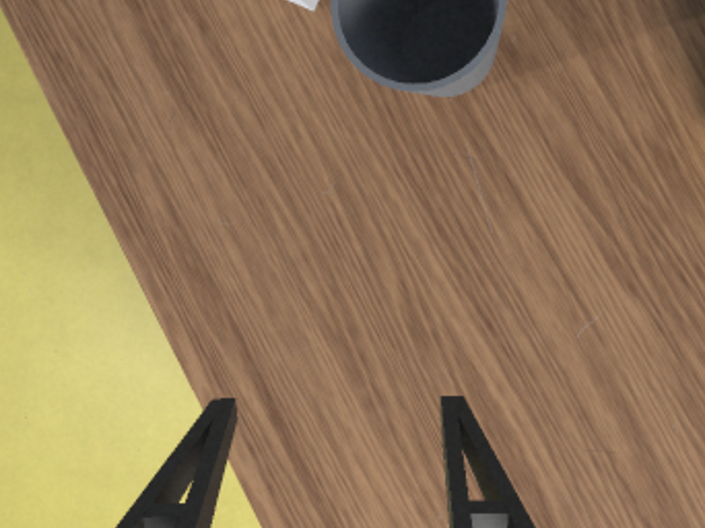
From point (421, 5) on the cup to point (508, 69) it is 0.053 m.
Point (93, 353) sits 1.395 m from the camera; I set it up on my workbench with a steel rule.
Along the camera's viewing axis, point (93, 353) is 1.395 m out.
